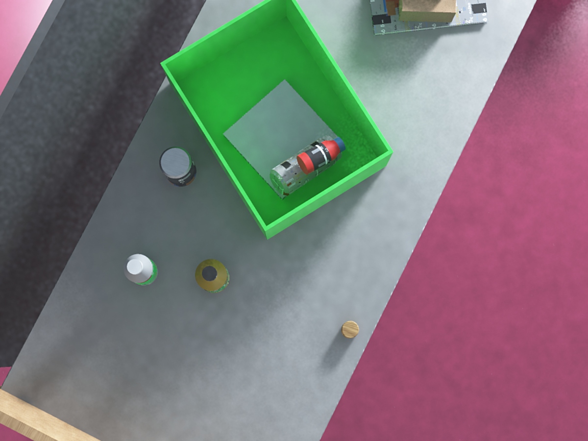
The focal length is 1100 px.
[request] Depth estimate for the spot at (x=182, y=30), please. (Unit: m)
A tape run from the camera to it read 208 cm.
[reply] 2.08 m
